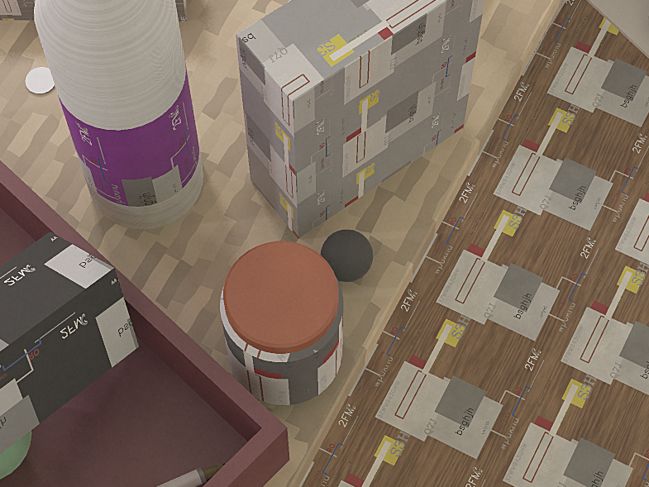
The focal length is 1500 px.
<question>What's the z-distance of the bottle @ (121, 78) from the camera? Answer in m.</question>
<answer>0.924 metres</answer>
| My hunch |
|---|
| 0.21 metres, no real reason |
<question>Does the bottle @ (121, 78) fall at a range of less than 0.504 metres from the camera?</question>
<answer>No</answer>
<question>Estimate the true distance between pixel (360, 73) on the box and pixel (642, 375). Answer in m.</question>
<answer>1.22 metres</answer>
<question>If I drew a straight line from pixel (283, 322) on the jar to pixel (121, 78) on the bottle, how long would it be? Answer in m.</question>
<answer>0.188 metres</answer>
